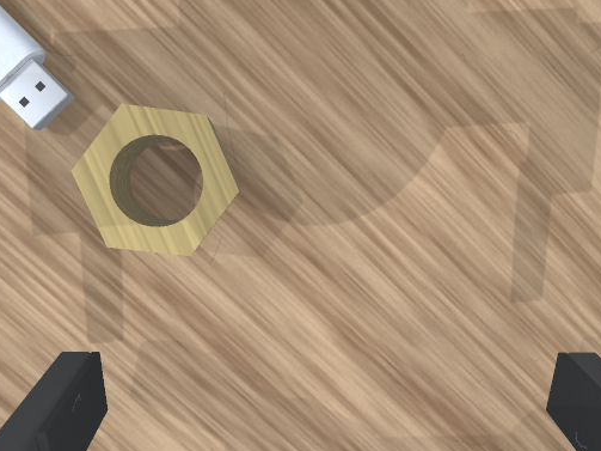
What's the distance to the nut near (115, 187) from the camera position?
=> The nut near (115, 187) sits about 10.2 centimetres away.
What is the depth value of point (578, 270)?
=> Roughly 13.1 centimetres from the viewpoint.
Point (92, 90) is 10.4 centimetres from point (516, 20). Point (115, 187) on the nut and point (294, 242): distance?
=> 4.3 centimetres
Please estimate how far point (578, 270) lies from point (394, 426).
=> It comes to 6.3 centimetres.
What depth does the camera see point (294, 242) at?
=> 11 centimetres.
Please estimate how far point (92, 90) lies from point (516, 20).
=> Straight line: 10.4 centimetres.
